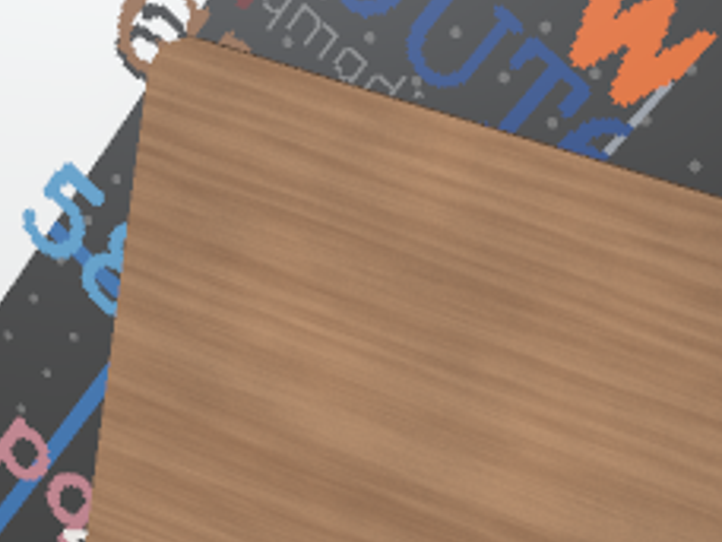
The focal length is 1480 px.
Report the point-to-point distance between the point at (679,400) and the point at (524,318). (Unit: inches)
Approx. 1.3 in.
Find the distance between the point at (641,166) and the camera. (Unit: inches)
Approx. 10.5 in.
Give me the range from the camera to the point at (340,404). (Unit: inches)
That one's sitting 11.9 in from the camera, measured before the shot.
11.9 in.
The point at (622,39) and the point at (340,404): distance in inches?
Approx. 3.7 in.
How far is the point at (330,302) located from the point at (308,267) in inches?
Approx. 0.3 in.
